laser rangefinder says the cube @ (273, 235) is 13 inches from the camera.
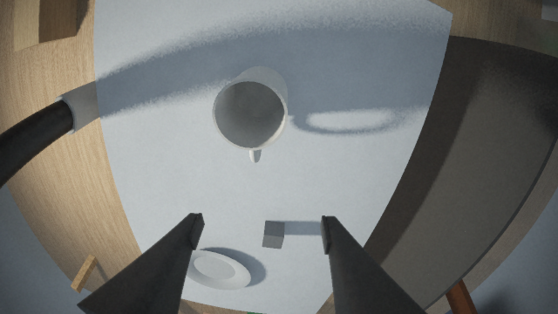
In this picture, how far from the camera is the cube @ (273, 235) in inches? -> The range from the camera to the cube @ (273, 235) is 13 inches.
